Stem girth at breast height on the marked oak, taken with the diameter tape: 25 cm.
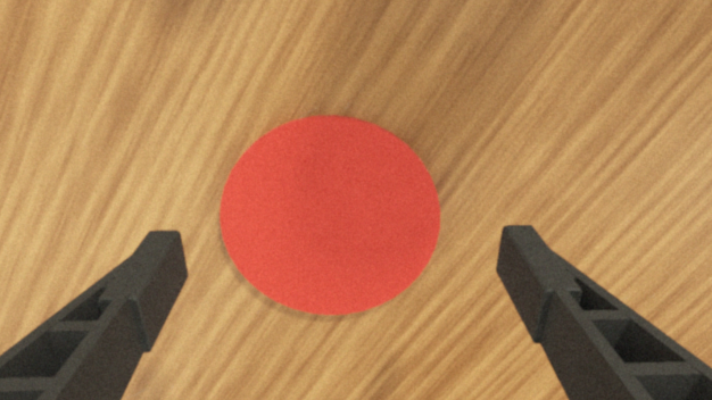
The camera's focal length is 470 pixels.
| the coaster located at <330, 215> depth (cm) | 20.5 |
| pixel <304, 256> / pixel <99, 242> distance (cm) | 9.4 |
